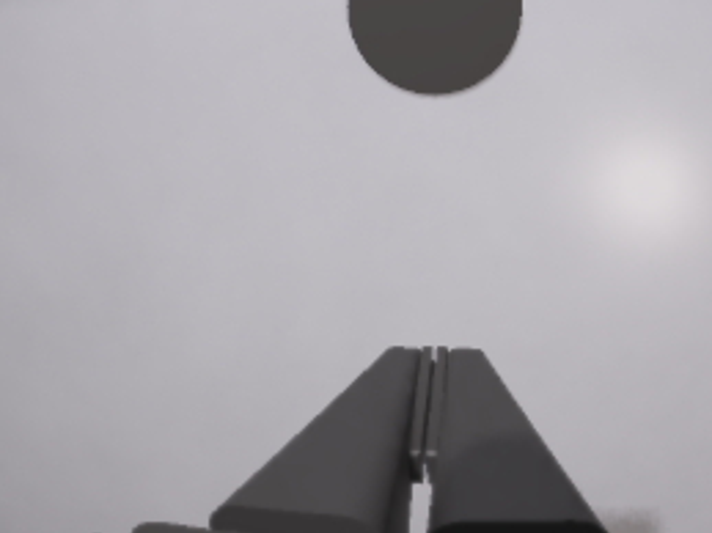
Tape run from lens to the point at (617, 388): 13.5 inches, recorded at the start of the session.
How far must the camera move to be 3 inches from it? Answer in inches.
10.5 inches

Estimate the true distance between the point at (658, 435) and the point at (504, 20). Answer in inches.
8.9 inches

